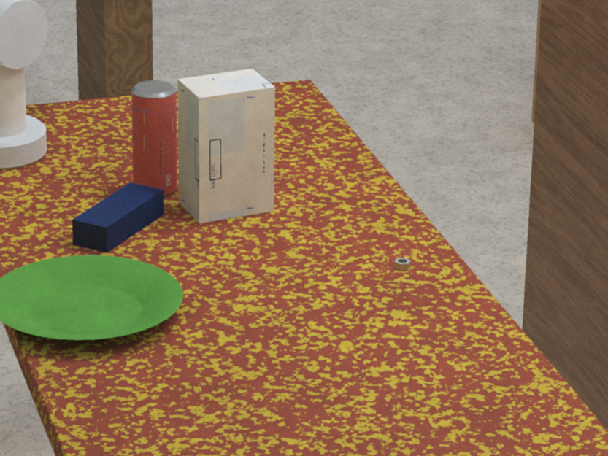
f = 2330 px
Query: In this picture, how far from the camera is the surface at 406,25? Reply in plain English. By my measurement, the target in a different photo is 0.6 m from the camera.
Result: The camera is separated from the surface at 406,25 by 5.37 m.
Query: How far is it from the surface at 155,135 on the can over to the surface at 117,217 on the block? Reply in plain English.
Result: Between the surface at 155,135 on the can and the surface at 117,217 on the block, the distance is 0.14 m.
